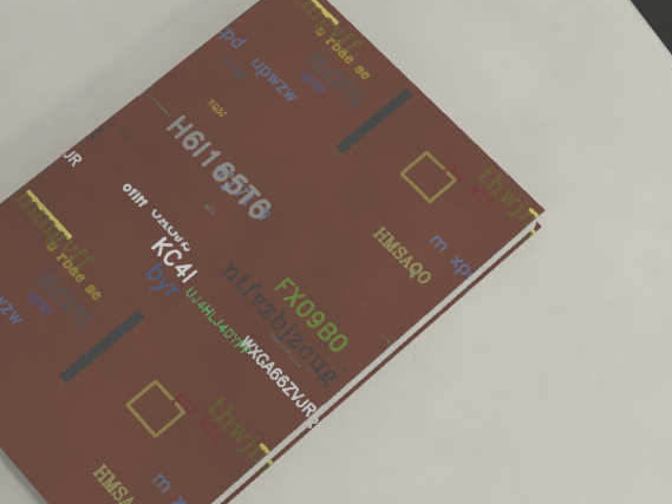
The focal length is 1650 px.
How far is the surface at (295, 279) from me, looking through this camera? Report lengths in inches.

23.2

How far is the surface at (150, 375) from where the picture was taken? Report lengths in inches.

22.7

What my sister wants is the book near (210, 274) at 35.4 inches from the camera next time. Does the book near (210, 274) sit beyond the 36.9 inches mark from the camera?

no

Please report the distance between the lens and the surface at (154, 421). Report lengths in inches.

22.5

